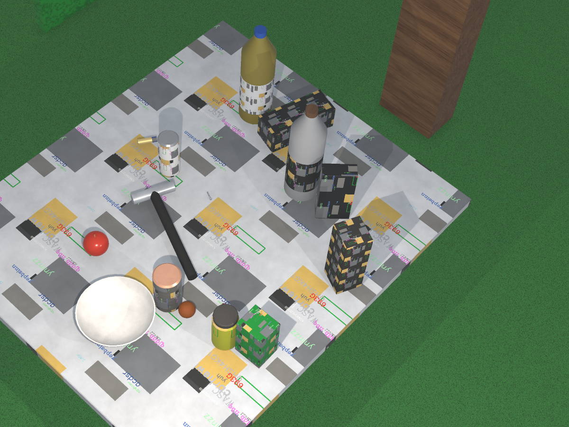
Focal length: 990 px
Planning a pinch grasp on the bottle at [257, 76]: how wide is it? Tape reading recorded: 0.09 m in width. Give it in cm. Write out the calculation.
Physical size = 9.0 cm (as stated)
No estimate is needed, so the answer is 9.0 cm.
